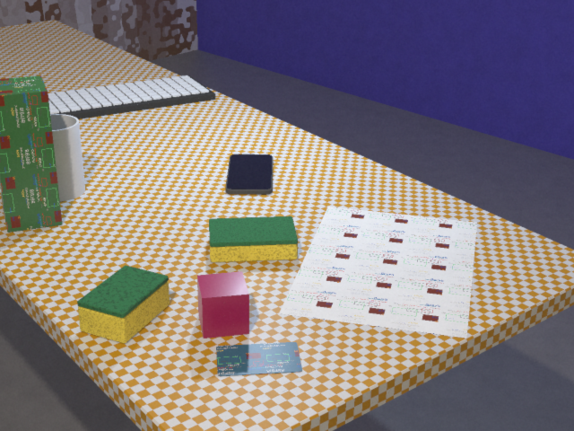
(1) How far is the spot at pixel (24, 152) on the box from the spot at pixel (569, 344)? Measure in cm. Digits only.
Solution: 153.4
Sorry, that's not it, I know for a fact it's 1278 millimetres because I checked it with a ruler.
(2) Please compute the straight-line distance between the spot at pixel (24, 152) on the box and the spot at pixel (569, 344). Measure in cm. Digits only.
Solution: 127.8
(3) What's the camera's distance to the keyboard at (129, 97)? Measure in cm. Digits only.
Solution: 137.4
